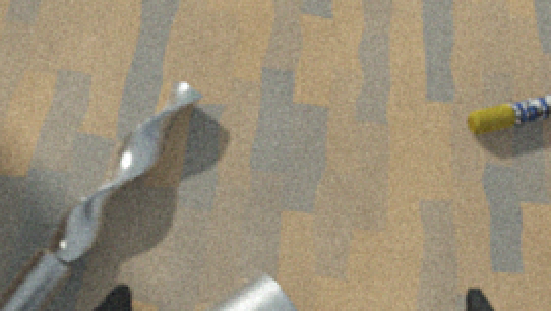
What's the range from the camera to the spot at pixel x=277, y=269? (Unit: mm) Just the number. 217
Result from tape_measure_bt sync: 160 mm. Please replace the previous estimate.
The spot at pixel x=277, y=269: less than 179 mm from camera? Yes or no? Yes
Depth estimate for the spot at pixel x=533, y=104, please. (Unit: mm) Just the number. 173
